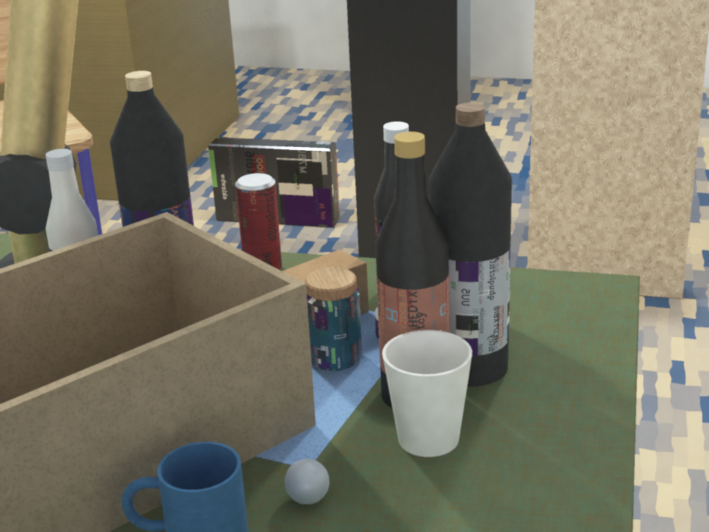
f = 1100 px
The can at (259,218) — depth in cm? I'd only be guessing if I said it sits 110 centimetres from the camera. 146
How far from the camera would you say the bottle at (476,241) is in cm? 116
